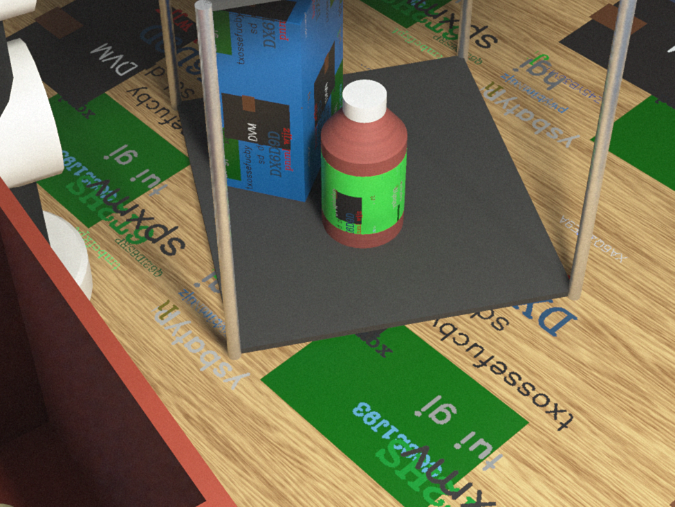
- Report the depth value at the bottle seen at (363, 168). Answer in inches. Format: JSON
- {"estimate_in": 37.5}
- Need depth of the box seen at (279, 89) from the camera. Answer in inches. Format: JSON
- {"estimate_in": 38.3}
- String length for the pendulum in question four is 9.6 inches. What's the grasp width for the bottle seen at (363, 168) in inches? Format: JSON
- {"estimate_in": 2.3}
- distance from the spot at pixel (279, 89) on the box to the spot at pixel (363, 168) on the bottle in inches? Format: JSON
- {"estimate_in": 3.3}
